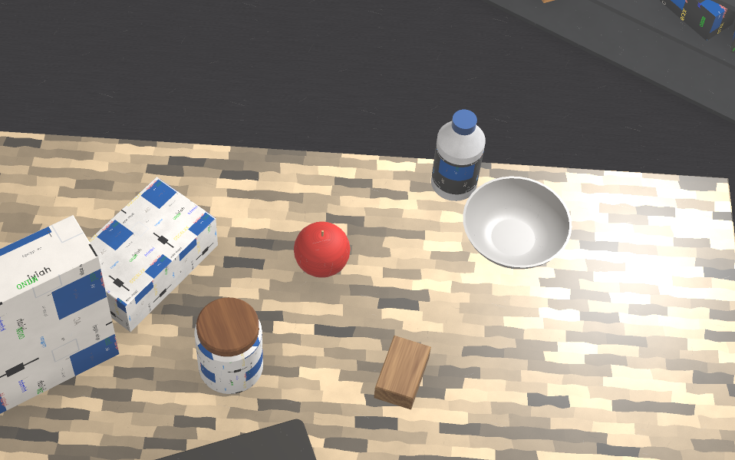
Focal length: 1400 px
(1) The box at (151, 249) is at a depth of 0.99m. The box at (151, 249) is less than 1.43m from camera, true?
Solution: yes
